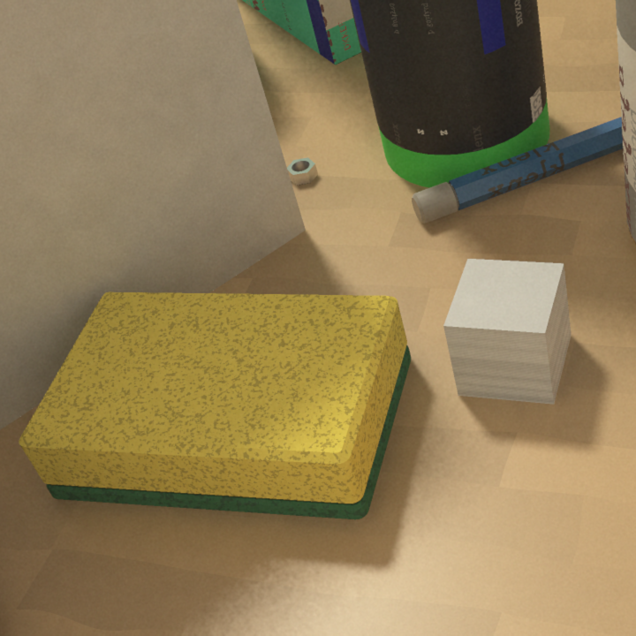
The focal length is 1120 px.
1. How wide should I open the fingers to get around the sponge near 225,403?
roughly 2.6 in
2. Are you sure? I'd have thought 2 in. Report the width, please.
roughly 2.6 in
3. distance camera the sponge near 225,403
roughly 11.9 in
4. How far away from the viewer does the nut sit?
roughly 16.2 in
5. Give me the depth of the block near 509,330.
roughly 11.8 in
